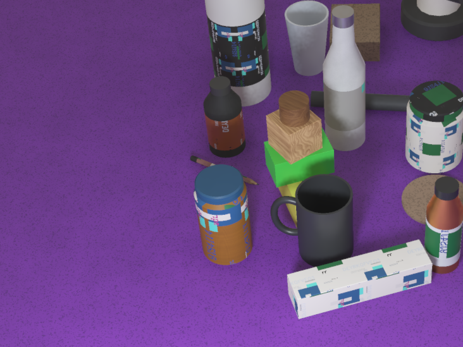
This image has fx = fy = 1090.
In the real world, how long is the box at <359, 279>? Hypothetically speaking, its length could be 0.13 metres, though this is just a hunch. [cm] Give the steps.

Distance from the camera: about 139.9 cm
Opposite edges: (290, 297), (430, 259)
Size in the image = sqrt((430 - 290)^2 + (297 - 259)^2) = 145 px
Actual size = distance from the camera * size in the image / focal length = 139.9 * 145 / 1090 = 18.6 cm
